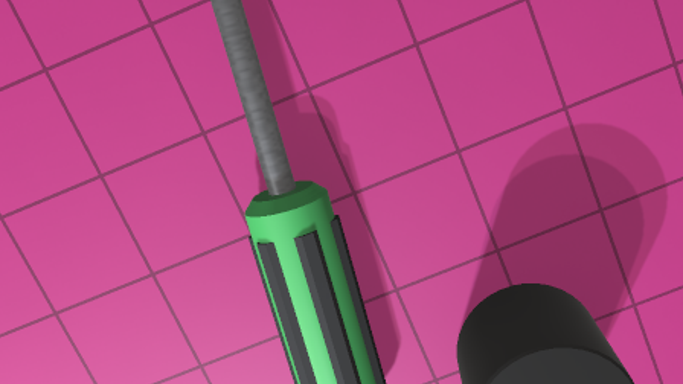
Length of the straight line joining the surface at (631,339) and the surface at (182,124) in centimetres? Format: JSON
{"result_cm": 14.1}
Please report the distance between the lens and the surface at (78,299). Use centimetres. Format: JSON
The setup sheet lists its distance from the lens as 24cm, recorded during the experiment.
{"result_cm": 24}
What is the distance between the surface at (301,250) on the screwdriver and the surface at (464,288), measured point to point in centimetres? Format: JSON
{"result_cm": 5.5}
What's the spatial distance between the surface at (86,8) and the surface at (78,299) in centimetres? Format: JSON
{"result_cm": 8.3}
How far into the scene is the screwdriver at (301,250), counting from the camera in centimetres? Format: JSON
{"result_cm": 20.8}
